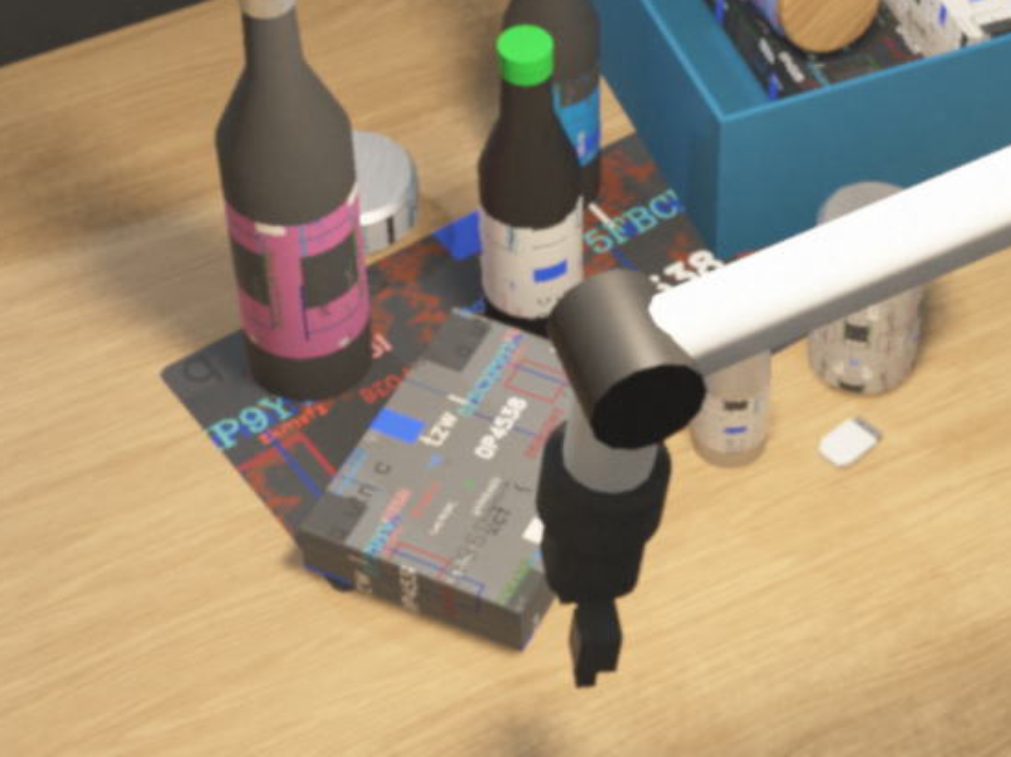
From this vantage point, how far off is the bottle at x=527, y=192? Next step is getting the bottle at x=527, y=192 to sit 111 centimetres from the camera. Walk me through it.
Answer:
Physical size ≈ 5.9 cm
Opposite edges: (477, 183), (581, 183)
Apparent size = 581 − 477 = 104 px
Focal length ≈ 2740 px
Depth = focal length × physical size ÷ apparent size = 2740 × 5.9 ÷ 104 = 155.4 cm
